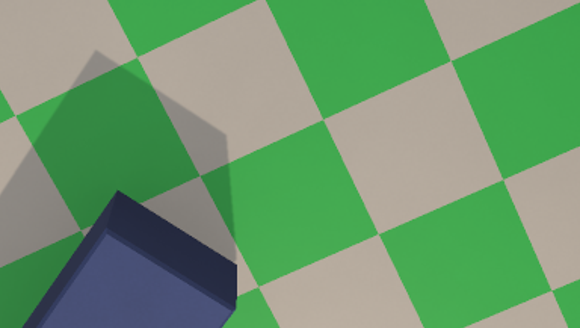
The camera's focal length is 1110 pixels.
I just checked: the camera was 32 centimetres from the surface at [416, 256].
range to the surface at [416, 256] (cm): 32
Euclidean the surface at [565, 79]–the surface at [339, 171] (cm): 7
